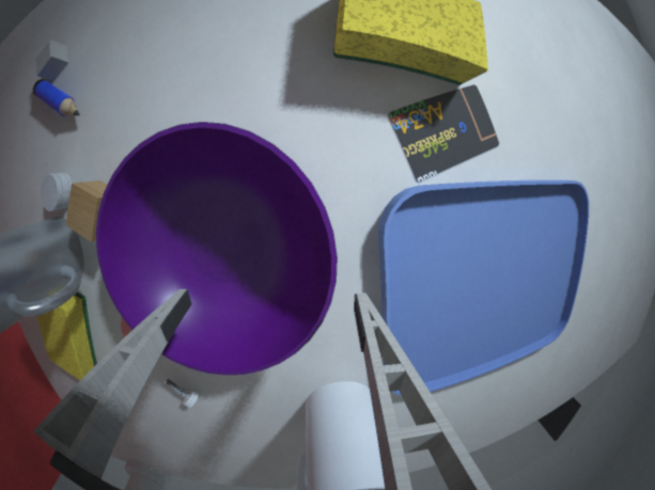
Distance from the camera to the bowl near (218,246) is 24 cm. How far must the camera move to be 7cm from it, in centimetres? 17cm.
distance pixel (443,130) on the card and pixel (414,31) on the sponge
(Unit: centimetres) 10.6cm.
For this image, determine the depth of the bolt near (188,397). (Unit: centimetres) 27.6cm.
